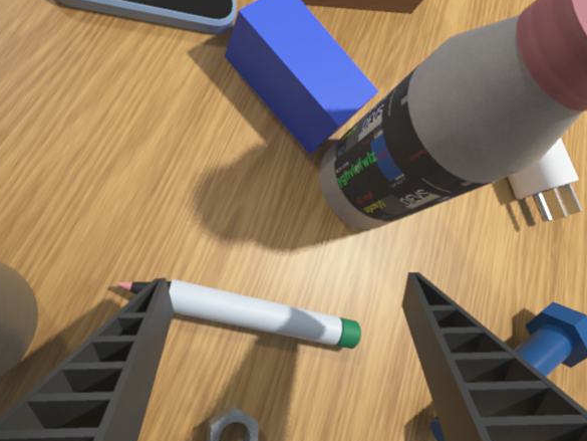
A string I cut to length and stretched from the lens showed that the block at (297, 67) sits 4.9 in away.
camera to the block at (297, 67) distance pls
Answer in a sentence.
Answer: The depth is 4.9 in.
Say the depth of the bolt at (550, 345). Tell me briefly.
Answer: 5.7 in from the camera.
